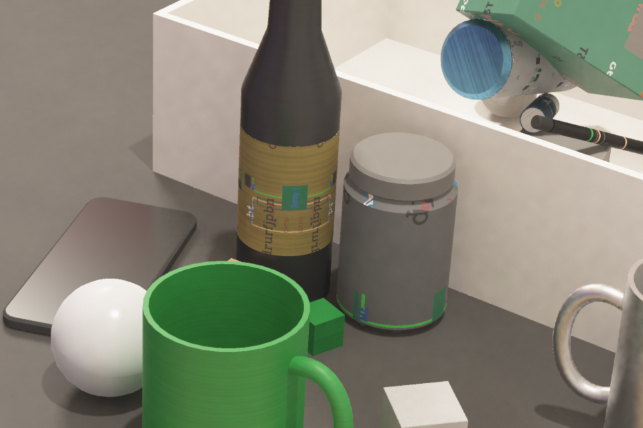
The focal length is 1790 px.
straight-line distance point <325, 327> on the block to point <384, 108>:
14.8 centimetres
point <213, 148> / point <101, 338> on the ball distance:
26.3 centimetres
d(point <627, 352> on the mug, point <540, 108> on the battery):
28.4 centimetres
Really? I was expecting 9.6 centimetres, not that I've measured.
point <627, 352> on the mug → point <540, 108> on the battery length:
28.4 centimetres
